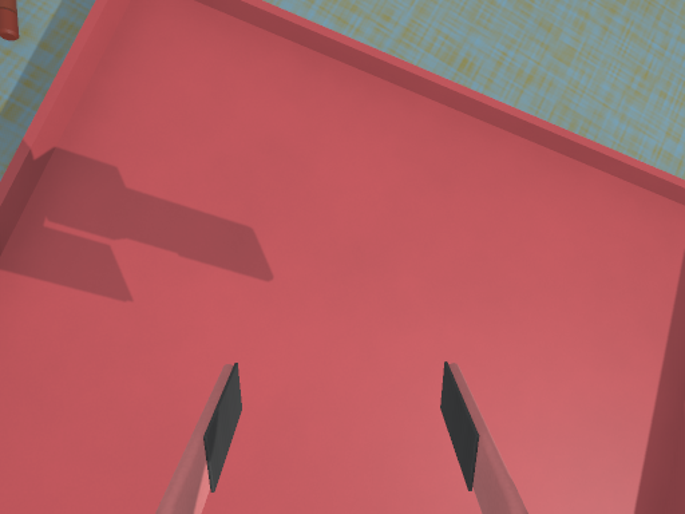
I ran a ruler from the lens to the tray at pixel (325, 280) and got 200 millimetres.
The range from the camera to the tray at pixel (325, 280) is 200 millimetres.
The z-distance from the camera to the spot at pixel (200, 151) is 199 millimetres.
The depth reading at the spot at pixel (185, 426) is 182 millimetres.
